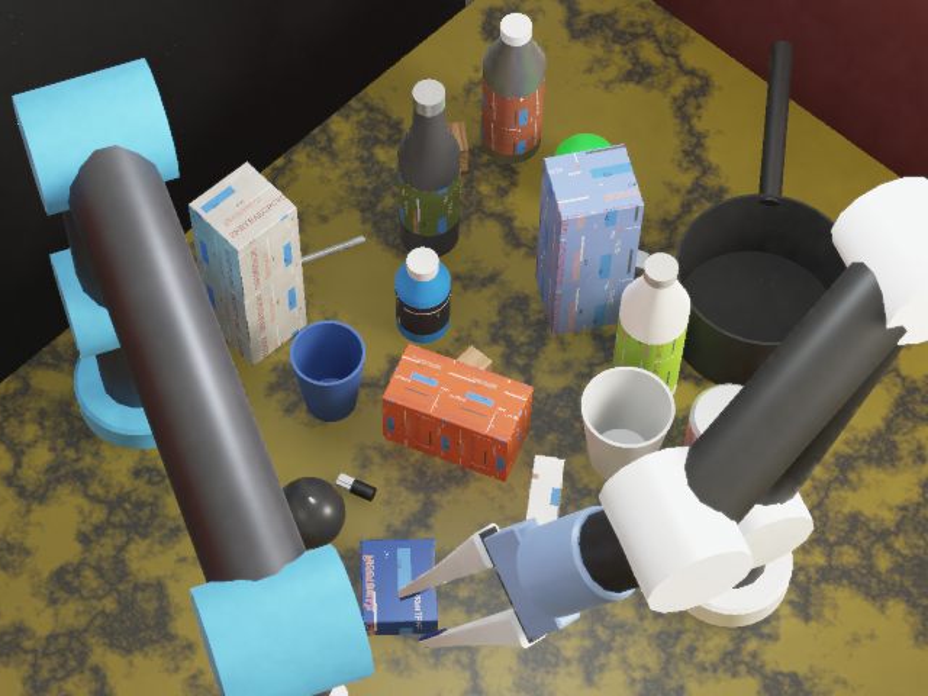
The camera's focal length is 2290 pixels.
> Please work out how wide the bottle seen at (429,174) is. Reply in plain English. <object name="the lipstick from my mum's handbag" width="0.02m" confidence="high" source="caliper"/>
The true width of the bottle seen at (429,174) is 0.06m.
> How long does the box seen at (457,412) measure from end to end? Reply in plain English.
Along its longest axis, the box seen at (457,412) measures 0.13m.
